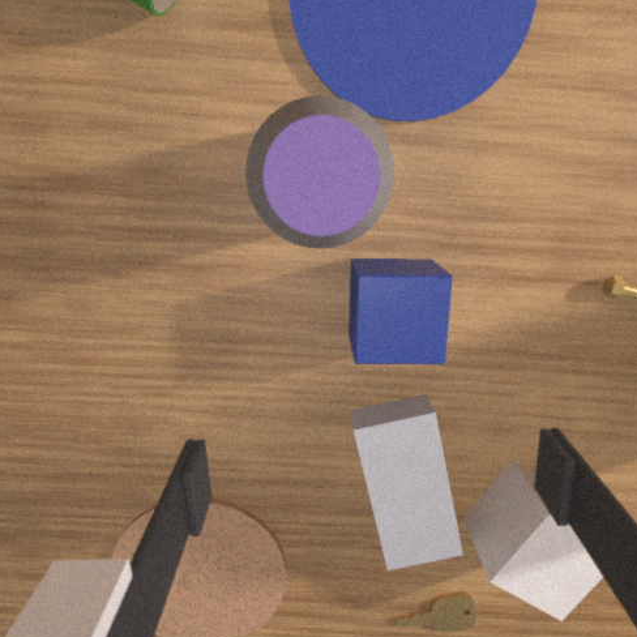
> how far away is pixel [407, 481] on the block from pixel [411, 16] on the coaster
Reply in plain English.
The straight-line distance between pixel [411, 16] on the coaster and pixel [407, 481] on the block is 21.2 cm.
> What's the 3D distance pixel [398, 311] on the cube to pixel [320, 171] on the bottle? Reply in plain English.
As the crow flies, pixel [398, 311] on the cube to pixel [320, 171] on the bottle is 9.3 cm.
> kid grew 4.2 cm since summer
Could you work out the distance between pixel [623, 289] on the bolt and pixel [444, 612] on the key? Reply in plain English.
Between pixel [623, 289] on the bolt and pixel [444, 612] on the key, the distance is 20.8 cm.
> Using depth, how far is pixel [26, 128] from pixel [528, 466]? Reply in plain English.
Pixel [26, 128] and pixel [528, 466] are 29.8 cm apart.
